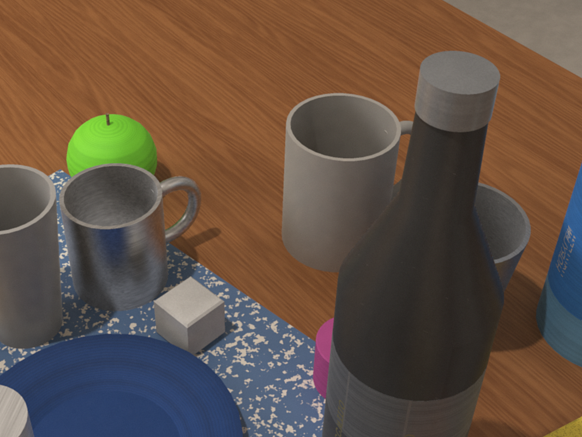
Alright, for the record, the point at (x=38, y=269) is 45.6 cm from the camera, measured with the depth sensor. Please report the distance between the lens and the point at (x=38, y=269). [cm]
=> 45.6 cm
